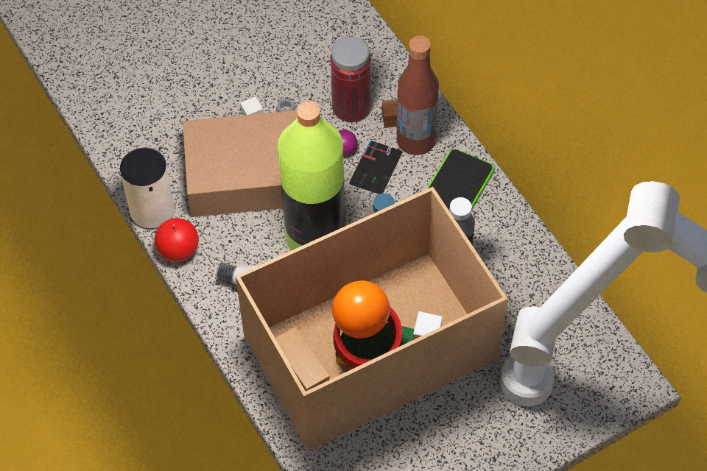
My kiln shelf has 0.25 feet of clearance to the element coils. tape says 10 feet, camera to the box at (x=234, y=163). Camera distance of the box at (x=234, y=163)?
10 feet

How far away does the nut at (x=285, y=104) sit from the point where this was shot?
10.5 feet

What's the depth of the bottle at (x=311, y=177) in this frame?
9.1 feet

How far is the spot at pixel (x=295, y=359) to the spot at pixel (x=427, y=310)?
0.9 feet

